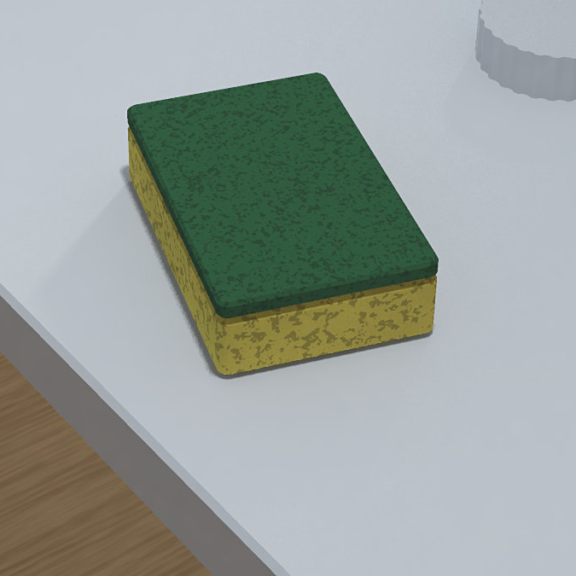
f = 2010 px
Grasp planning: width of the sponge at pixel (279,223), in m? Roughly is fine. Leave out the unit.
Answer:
0.08
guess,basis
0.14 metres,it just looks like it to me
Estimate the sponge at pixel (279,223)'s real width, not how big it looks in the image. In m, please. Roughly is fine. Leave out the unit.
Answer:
0.08
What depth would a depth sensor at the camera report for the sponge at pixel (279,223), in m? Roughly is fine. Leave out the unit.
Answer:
0.6
